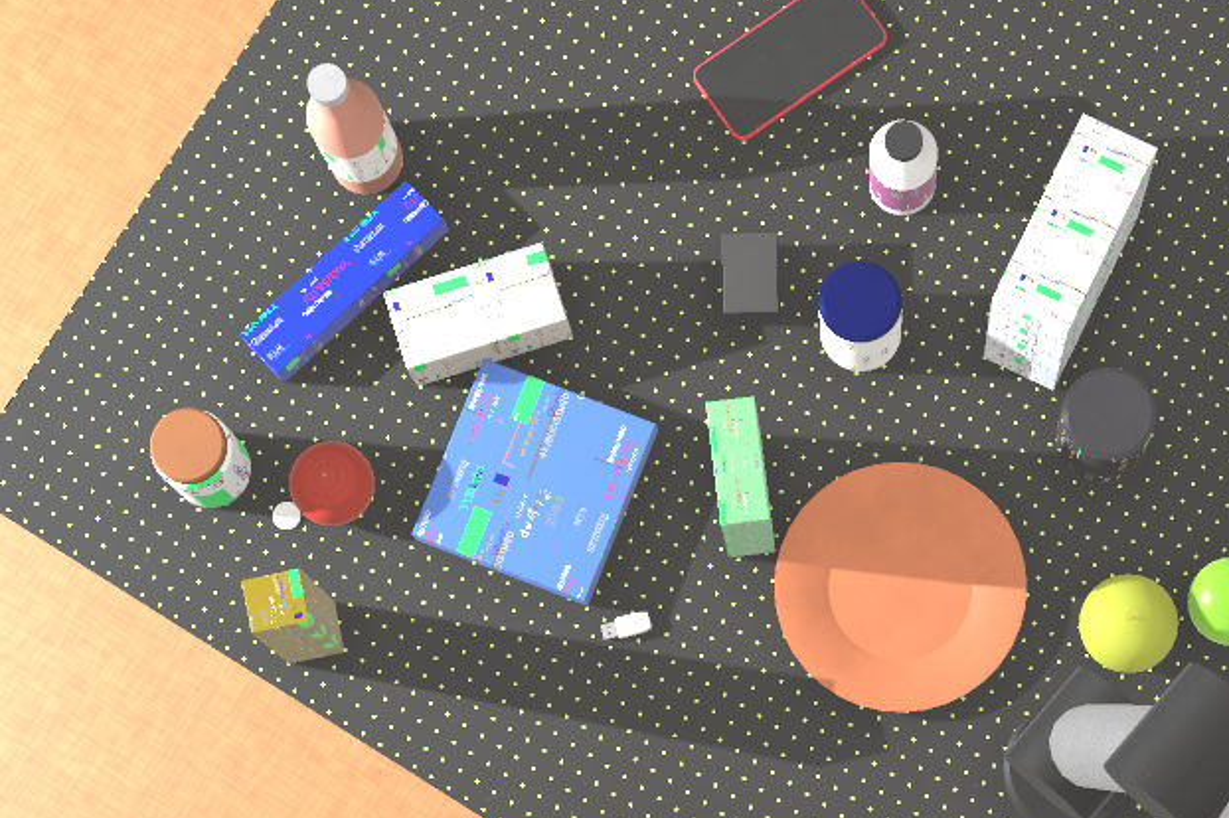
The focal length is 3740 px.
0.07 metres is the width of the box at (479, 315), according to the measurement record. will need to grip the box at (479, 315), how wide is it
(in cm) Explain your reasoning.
Real size = 7.0 cm (given)
Answer: 7.0 cm
